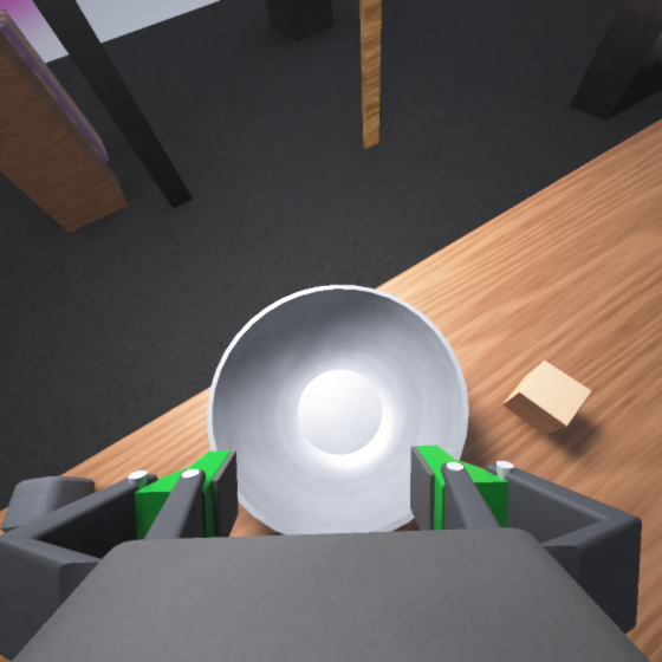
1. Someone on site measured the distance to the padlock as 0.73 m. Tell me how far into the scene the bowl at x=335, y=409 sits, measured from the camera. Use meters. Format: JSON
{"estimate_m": 0.224}
